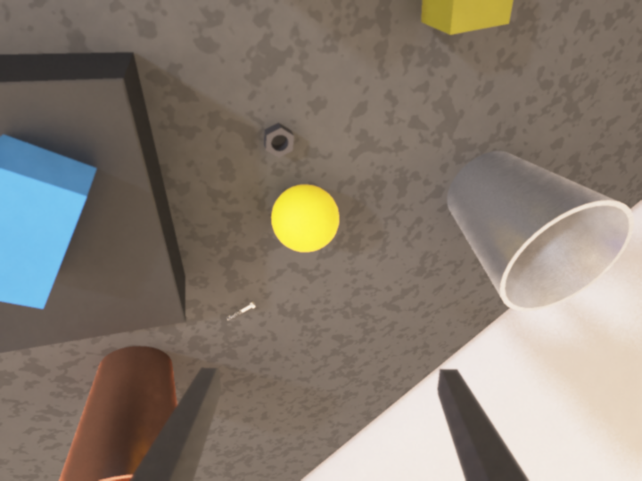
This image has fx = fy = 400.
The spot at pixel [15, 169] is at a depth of 14.9 cm.
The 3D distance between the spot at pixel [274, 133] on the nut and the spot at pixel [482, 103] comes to 14 cm.
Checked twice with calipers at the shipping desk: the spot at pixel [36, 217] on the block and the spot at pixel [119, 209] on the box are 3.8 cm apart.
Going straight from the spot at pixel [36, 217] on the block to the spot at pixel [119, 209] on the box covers 3.8 cm.
